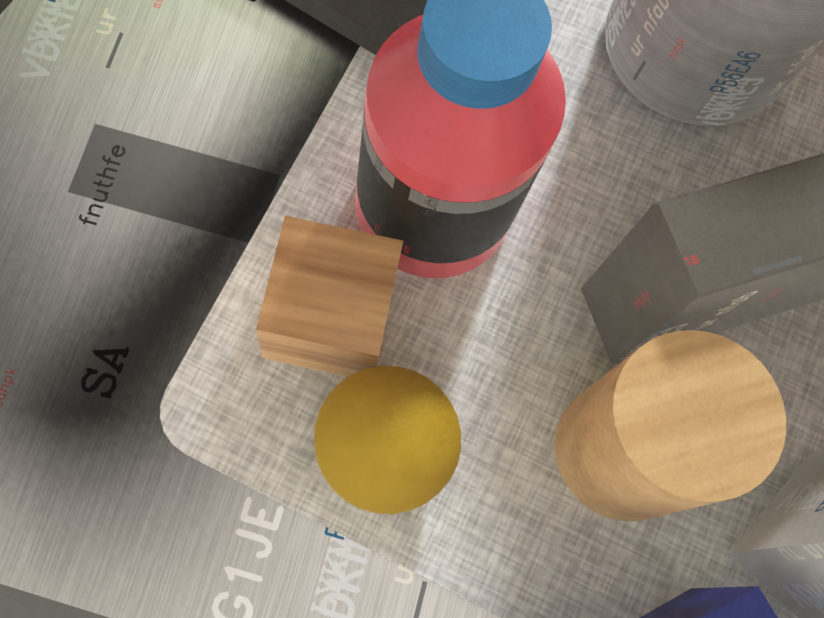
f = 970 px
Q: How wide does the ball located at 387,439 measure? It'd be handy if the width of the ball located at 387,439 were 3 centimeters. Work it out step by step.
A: Distance from the camera ≈ 27.2 cm
Edge pixels: (314, 440), (461, 440)
Apparent span = 461 − 314 = 147 px
Physical span = distance from the camera × apparent span ÷ focal length = 27.2 × 147 ÷ 970 = 4.1 cm
